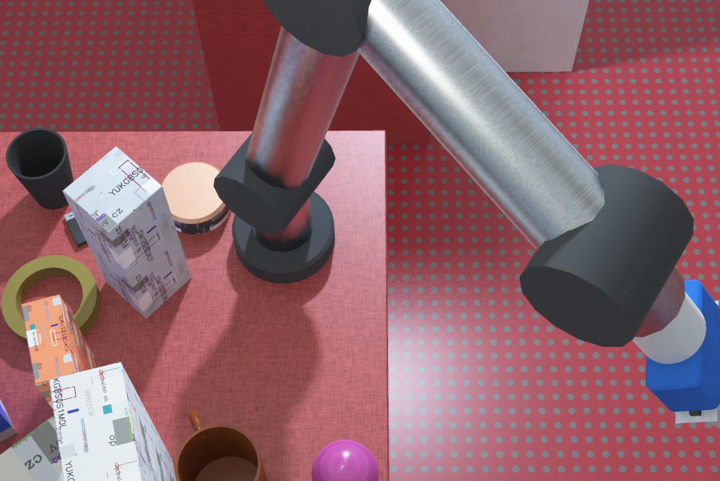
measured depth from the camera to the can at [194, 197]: 134.8 cm
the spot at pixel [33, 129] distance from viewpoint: 133.2 cm
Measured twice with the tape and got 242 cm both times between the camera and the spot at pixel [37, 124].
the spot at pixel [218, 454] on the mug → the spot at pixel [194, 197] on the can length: 29.9 cm
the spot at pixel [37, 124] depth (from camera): 242 cm
